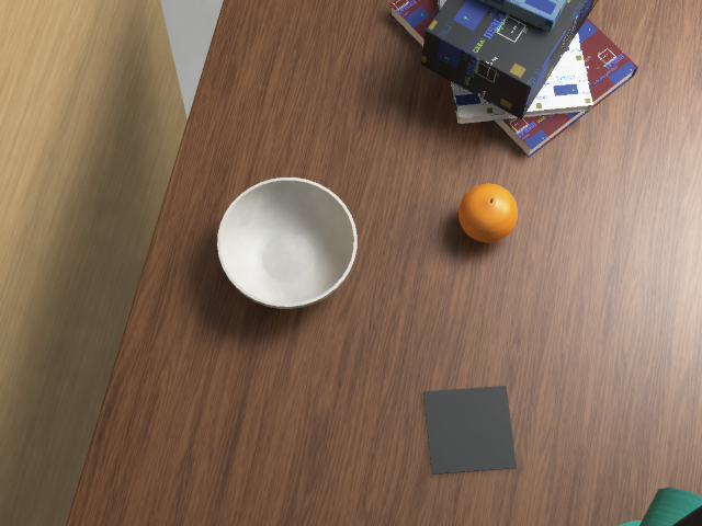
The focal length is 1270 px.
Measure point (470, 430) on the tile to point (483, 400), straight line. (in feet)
0.1
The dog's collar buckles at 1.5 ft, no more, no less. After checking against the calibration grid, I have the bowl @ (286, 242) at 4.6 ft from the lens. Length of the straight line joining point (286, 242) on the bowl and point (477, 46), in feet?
1
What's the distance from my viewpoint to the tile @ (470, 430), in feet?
4.4
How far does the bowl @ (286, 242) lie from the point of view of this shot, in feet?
4.6
